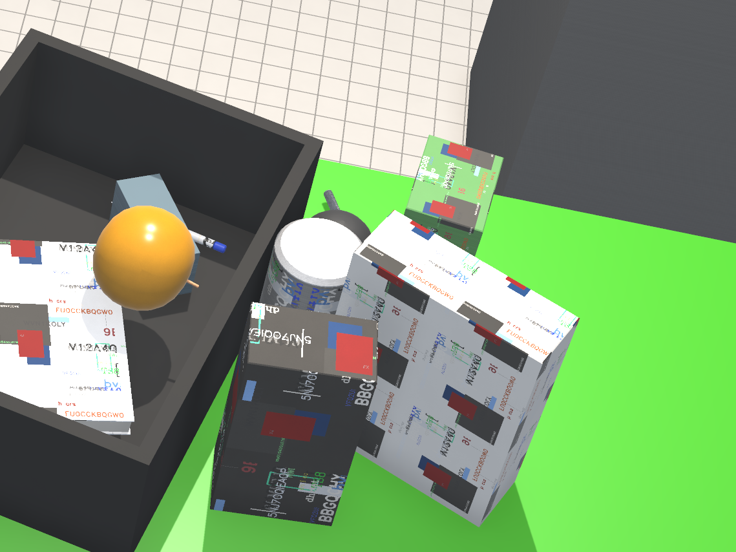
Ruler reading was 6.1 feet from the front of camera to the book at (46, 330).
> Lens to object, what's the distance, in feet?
6.1 feet
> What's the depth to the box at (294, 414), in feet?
approximately 5.7 feet
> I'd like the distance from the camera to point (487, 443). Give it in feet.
approximately 6 feet
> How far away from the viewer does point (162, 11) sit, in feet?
approximately 11.2 feet
